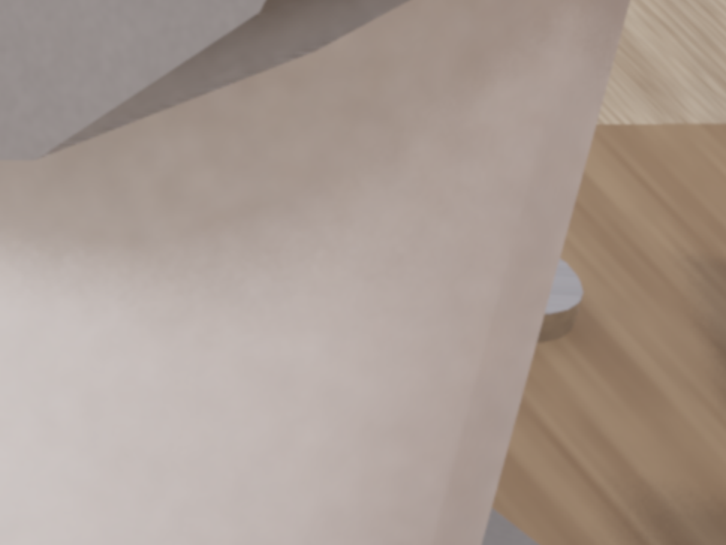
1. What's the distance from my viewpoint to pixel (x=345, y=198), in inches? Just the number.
14.8
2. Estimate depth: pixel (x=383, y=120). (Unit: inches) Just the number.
14.7
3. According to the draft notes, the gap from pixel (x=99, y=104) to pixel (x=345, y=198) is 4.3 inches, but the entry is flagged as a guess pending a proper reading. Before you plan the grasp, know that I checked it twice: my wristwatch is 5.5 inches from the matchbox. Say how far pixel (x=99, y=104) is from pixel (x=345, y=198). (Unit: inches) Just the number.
1.6
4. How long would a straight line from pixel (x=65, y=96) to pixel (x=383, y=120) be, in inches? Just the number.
1.5
